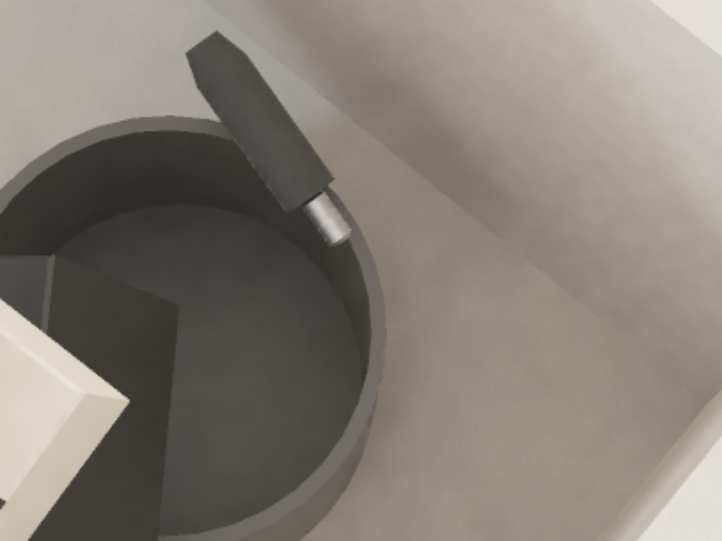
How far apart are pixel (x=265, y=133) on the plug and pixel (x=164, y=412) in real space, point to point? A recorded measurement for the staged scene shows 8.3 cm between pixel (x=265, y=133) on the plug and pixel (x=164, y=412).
8.3 cm

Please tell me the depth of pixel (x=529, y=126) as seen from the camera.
75.8 cm

